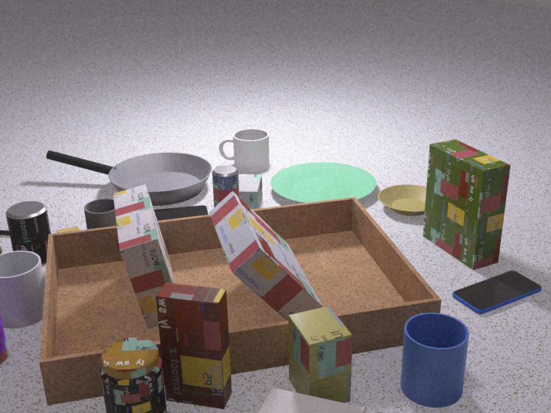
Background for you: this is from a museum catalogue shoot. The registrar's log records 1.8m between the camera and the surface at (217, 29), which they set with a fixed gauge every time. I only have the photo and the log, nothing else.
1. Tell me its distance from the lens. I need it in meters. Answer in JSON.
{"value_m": 1.8}
